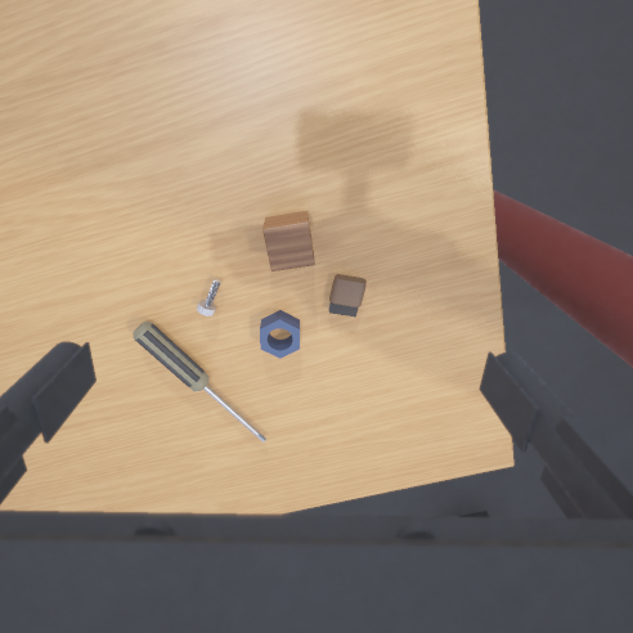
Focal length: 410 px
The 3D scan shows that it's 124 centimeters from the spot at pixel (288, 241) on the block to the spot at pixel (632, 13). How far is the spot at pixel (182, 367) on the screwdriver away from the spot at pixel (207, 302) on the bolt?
about 6 centimeters

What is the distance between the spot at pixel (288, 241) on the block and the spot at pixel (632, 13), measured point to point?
124 centimeters

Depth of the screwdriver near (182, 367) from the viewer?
about 33 centimeters

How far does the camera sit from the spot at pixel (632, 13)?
about 99 centimeters

